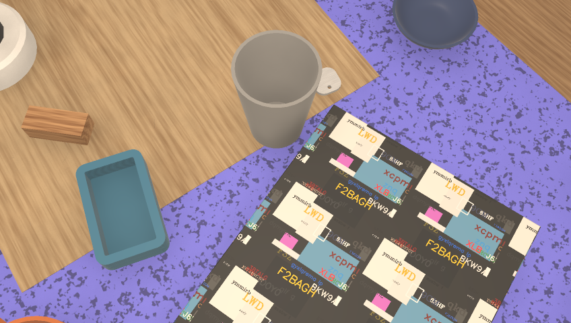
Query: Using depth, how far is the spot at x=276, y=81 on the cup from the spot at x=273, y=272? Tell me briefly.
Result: roughly 18.3 cm
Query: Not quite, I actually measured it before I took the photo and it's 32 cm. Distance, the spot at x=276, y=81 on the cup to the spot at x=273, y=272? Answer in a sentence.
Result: You said it's 32 cm.
